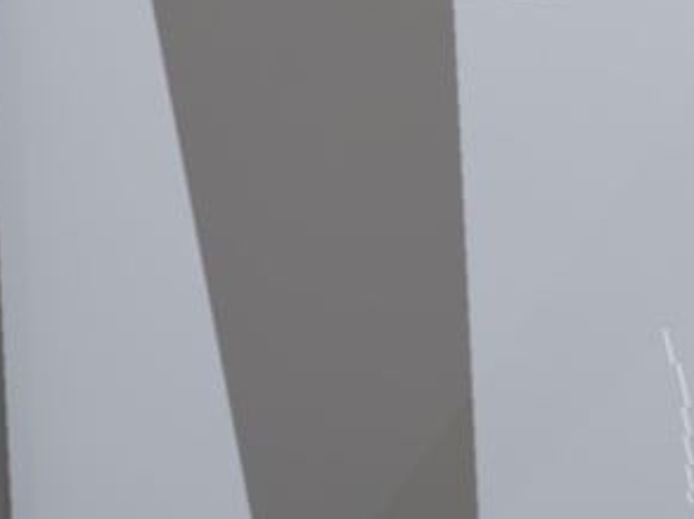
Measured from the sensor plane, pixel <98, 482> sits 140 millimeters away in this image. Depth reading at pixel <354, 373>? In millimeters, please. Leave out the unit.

125

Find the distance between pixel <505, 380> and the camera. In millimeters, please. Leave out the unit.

122

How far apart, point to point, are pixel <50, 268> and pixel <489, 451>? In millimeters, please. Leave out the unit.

43

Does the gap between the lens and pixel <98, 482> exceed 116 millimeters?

Yes.

